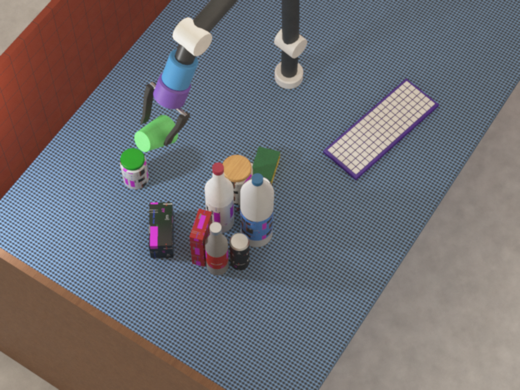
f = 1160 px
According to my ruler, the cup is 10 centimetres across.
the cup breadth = 10 centimetres.
